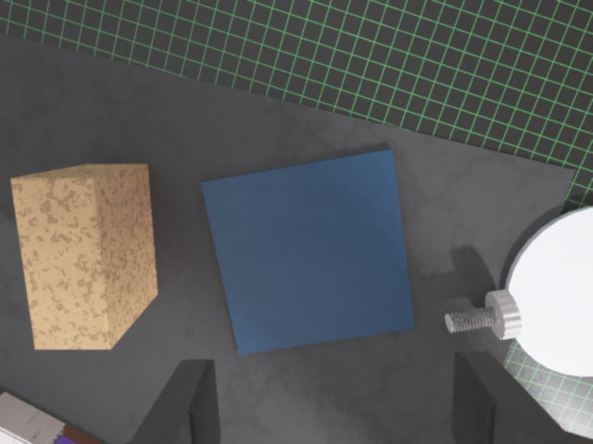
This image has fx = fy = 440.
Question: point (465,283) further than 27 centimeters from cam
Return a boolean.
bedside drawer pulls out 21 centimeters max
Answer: False

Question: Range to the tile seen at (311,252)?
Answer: 23 centimeters.

